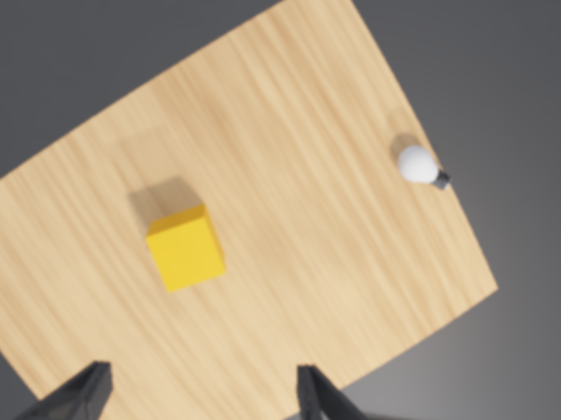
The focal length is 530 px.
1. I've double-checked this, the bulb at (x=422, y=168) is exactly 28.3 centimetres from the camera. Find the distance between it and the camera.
28.3 centimetres.
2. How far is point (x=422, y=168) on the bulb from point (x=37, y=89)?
21.9 centimetres.
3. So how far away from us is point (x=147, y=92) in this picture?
27.5 centimetres.
